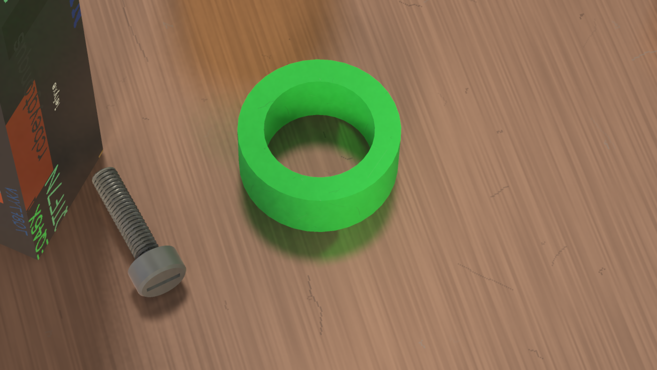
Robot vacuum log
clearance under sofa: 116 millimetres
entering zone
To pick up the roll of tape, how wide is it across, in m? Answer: 0.046 m
